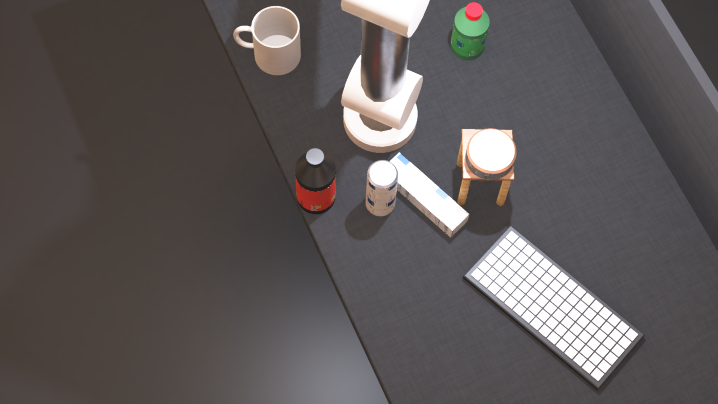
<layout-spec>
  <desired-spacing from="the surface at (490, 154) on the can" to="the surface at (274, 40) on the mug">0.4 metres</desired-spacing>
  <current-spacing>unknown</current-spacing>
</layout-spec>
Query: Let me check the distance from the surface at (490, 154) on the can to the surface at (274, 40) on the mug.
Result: The segment joining the surface at (490, 154) on the can and the surface at (274, 40) on the mug has a length of 0.5 metres.
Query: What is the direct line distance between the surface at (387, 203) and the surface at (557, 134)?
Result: Between the surface at (387, 203) and the surface at (557, 134), the distance is 0.4 metres.
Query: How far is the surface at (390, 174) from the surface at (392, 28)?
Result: The segment joining the surface at (390, 174) and the surface at (392, 28) has a length of 0.3 metres.
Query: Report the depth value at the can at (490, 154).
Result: Along the camera's viewing axis, the can at (490, 154) is 2.2 metres out.
